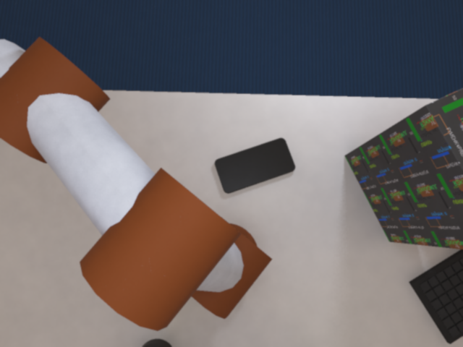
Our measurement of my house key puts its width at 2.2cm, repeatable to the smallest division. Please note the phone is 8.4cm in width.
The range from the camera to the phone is 77.7cm.
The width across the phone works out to 8.4cm.
